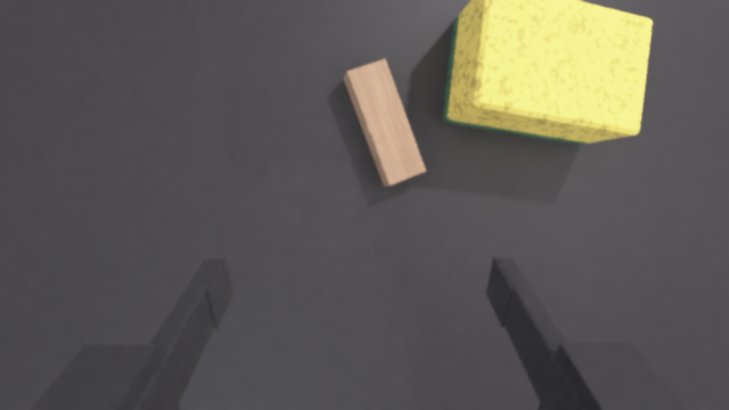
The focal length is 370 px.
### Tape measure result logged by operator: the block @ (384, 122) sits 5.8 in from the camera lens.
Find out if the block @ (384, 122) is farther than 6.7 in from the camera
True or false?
False.

